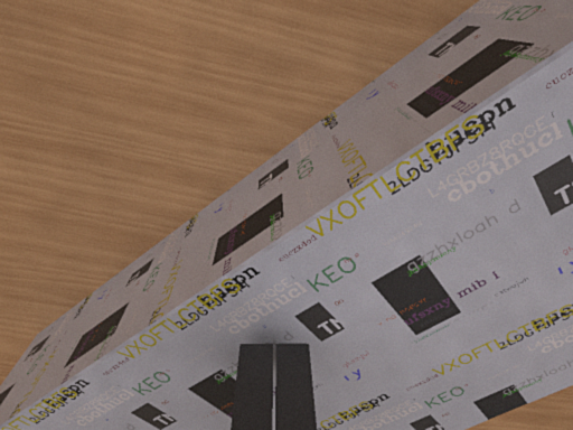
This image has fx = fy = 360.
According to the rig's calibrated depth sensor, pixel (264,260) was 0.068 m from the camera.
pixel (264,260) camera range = 0.068 m
